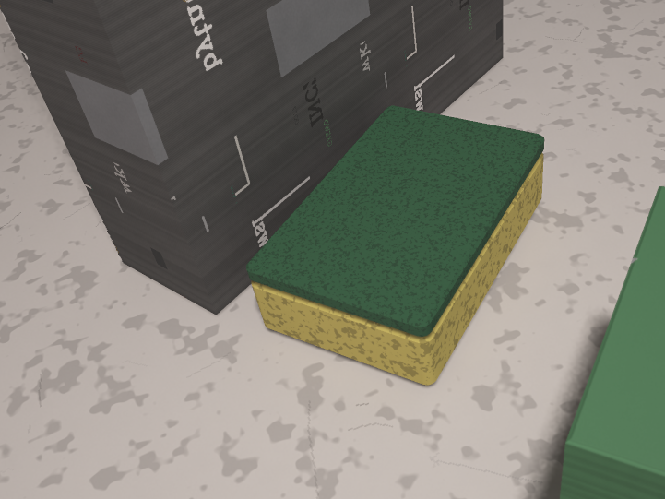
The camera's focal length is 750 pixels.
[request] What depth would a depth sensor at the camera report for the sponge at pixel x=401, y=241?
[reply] About 23.4 centimetres
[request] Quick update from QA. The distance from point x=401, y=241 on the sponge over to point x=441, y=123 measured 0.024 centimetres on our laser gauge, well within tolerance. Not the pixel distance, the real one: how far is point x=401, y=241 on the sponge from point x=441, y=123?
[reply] Roughly 6.5 centimetres. The 0.024 centimetres figure must have the wrong number or unit.
